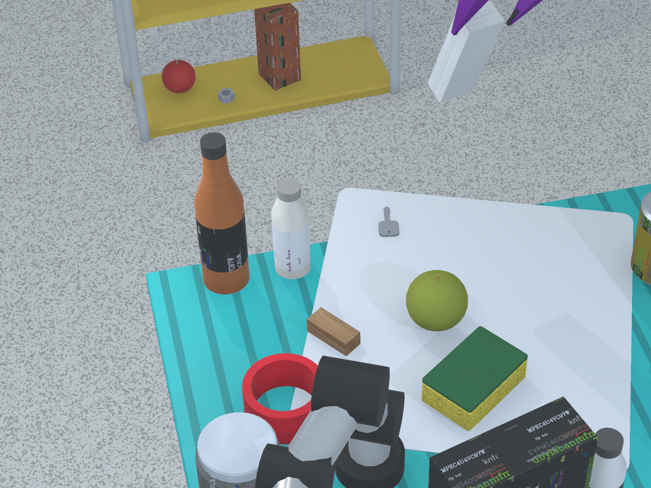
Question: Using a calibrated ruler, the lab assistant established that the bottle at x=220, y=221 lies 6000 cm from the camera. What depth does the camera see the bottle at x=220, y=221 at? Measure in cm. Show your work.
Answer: 6000 cm can't be right, so I'll go by the picture.
Physical span ≈ 6.0 cm
Endpoints: (195, 215), (244, 210)
Span in pixels = √((244 - 195)² + (215 - 210)²) = 49 px
Focal length ≈ 1470 px
Distance from the camera = focal length · physical span / span in pixels = 1470 · 6.0 / 49 = 180.0 cm
